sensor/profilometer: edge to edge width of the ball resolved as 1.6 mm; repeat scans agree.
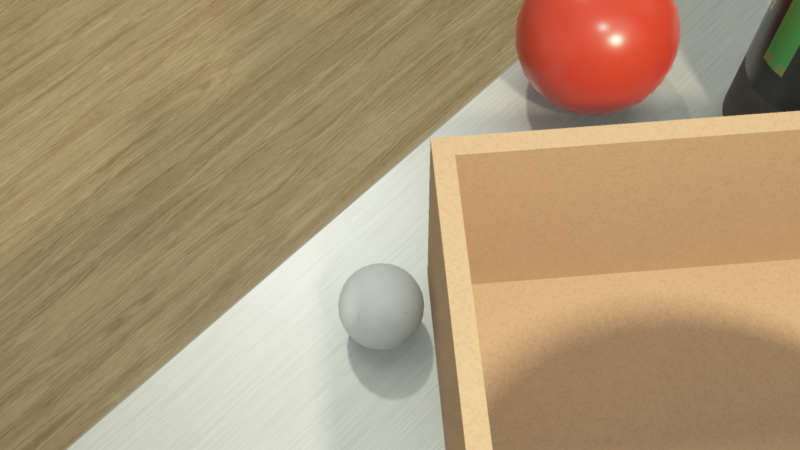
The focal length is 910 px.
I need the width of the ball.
It looks closer to 38 mm, so I'd double-check that 1.6 mm.
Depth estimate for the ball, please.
Its depth is about 403 mm.
